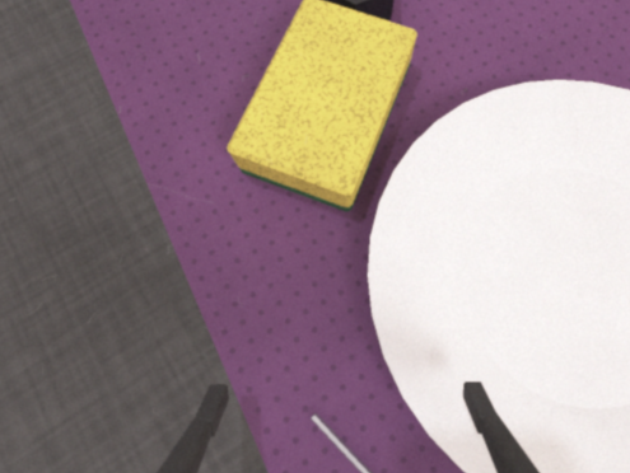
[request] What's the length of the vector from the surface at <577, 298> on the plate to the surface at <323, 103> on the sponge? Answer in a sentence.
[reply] That's roughly 13.9 cm.
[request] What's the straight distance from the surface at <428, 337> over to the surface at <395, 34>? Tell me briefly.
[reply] Approximately 13.5 cm.
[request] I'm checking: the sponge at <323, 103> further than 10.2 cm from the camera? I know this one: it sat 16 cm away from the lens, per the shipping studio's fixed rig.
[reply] Yes.
